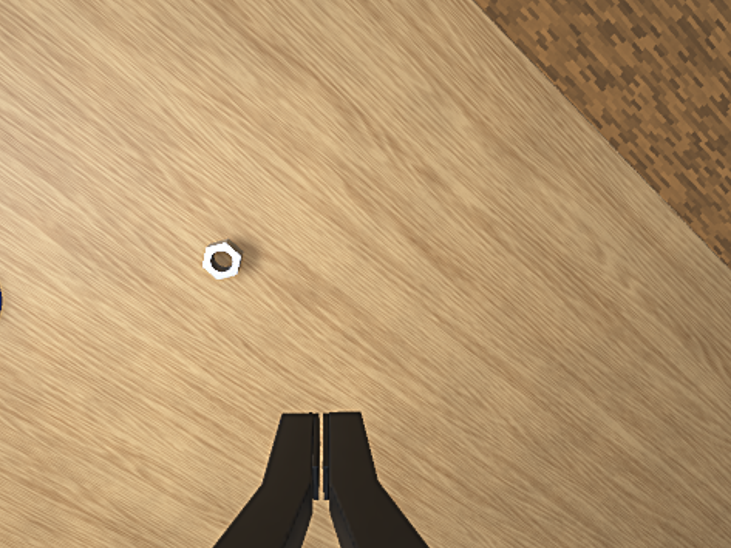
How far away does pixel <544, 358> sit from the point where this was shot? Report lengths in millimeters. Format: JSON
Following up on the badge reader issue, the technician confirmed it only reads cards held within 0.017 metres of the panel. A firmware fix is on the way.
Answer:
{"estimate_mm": 483}
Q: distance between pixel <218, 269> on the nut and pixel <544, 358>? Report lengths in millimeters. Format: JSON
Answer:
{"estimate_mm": 354}
